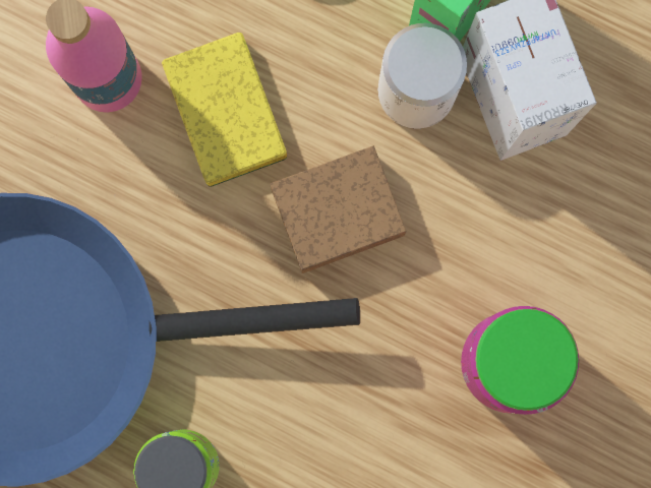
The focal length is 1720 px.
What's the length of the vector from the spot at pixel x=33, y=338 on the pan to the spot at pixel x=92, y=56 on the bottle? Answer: roughly 0.9ft
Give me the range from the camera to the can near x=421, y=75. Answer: roughly 4.4ft
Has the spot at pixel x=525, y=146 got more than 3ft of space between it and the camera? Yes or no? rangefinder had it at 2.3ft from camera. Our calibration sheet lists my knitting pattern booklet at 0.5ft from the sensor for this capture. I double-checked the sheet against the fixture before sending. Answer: no
